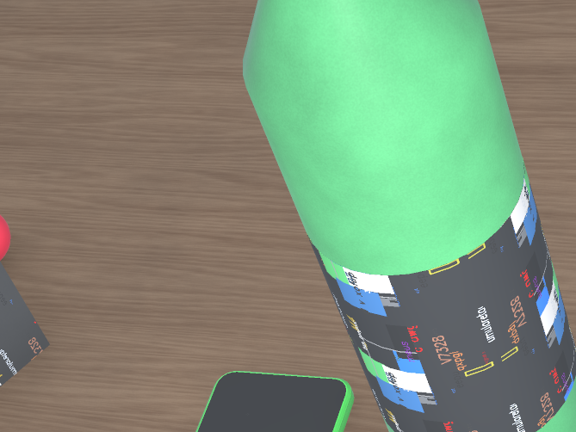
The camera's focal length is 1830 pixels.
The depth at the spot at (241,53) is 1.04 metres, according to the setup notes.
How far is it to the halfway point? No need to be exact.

0.52 metres.

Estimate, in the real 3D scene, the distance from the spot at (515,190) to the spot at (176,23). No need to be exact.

0.44 metres.

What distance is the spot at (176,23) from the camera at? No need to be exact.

1.08 metres.

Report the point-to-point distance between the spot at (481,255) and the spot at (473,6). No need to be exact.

0.1 metres.

